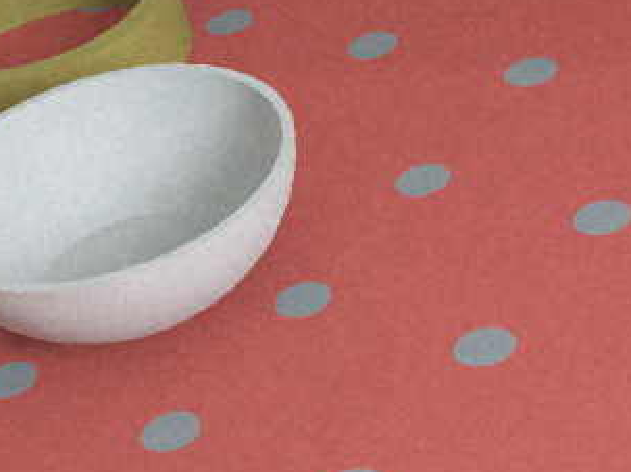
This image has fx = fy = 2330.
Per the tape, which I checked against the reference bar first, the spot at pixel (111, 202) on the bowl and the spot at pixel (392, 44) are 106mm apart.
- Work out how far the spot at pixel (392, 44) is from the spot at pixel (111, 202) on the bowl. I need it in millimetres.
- 106mm
